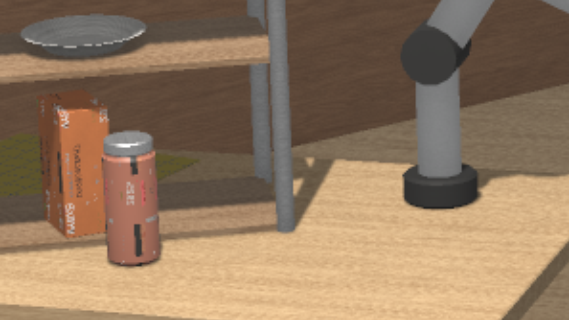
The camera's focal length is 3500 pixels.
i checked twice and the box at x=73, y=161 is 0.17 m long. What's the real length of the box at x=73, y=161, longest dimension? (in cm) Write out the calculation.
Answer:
True span = 17.0 cm (as stated)
Answer: 17.0 cm
